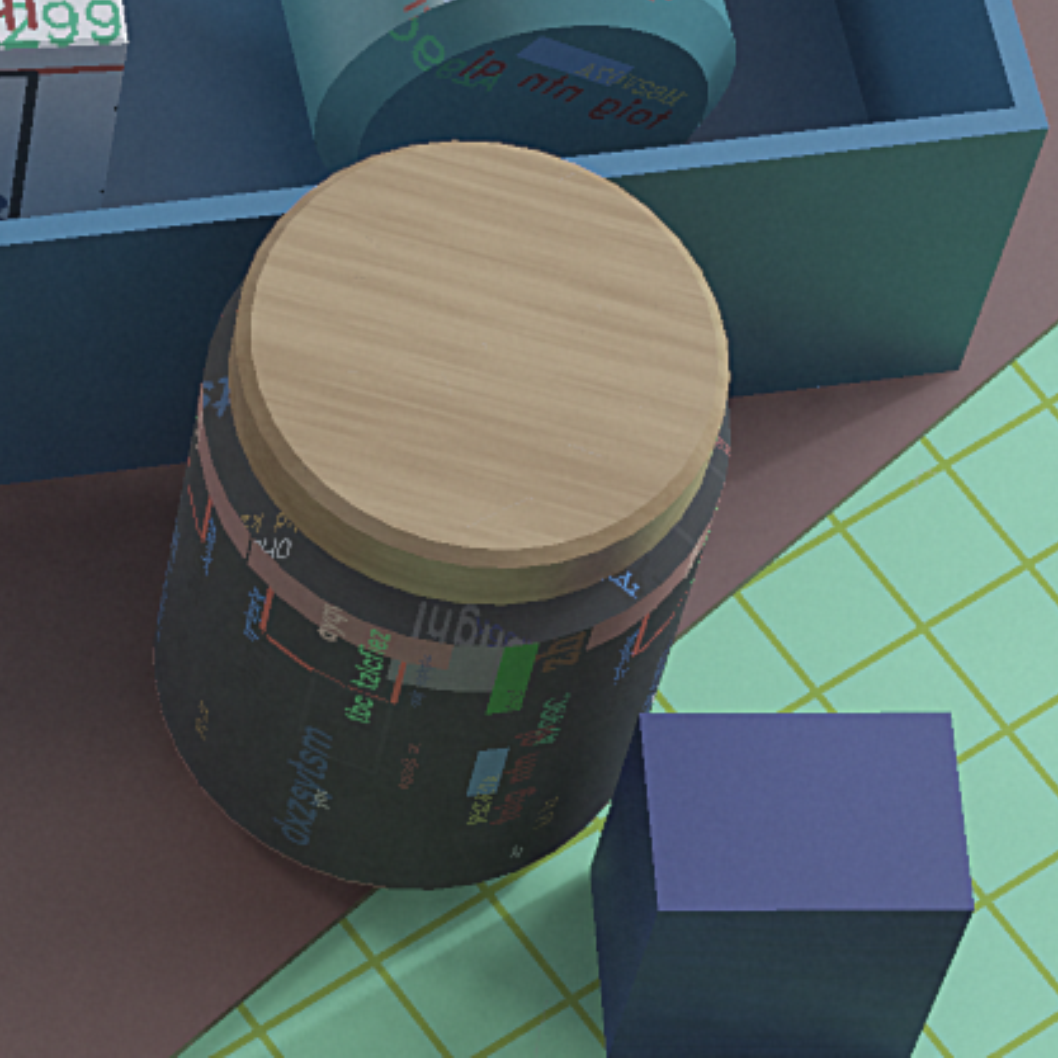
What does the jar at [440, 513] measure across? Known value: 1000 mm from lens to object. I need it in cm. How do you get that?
Depth ~ 100.0 cm (from the question)
Endpoints: (188, 465), (696, 566)
Size in pixels = sqrt((696 - 188)**2 + (566 - 465)**2) = 518 px
Focal length ~ 6940 px
Physical size = depth * size in pixels / focal length = 100.0 * 518 / 6940 = 7.5 cm
